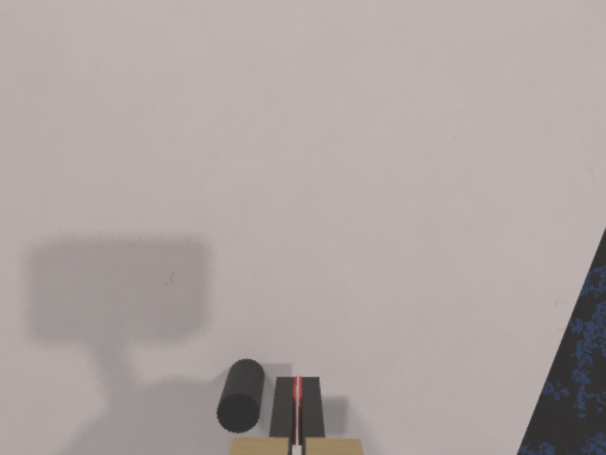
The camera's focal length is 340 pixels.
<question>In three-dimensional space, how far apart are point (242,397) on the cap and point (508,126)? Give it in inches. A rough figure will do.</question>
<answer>I get 7 inches.</answer>
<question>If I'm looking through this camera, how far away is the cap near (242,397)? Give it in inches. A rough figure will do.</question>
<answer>I'd estimate 6 inches.</answer>
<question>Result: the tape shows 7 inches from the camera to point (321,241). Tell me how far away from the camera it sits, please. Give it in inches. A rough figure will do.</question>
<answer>That's given as 7 inches.</answer>
